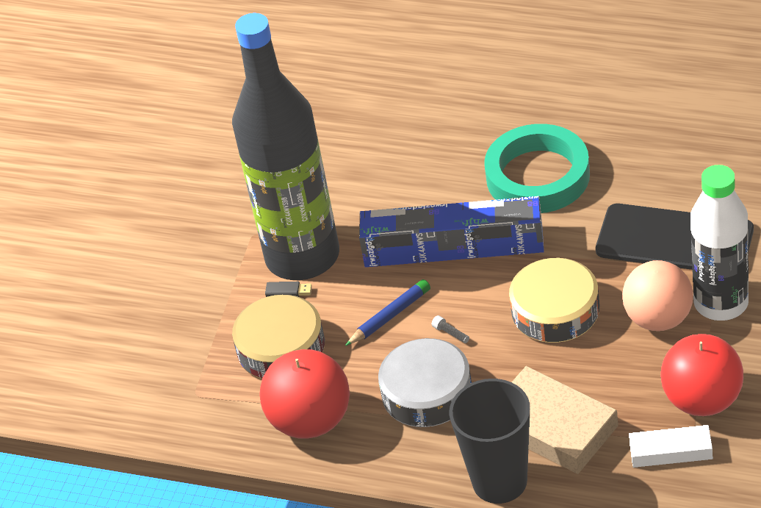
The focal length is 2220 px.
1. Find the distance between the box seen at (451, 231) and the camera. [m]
2.17 meters
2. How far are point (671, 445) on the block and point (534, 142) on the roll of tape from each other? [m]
0.43 meters
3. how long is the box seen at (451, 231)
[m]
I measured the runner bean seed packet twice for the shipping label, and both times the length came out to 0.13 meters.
0.18 meters
